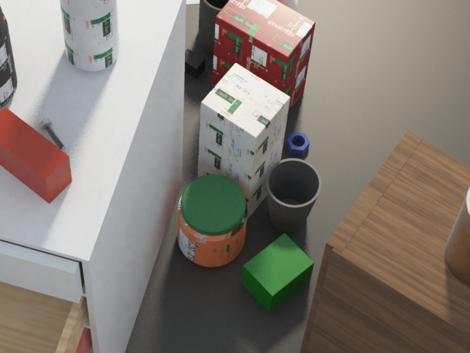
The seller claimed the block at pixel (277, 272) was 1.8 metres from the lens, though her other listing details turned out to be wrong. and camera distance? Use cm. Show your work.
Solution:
Actual size ~ 8.1 cm
Edges: (251, 293), (303, 251)
Size in the image = sqrt((303 - 251)**2 + (293 - 251)**2) = 67 px
Focal length ~ 1380 px
Depth = focal length * actual size / size in the image = 1380 * 8.1 / 67 = 166.8 cm
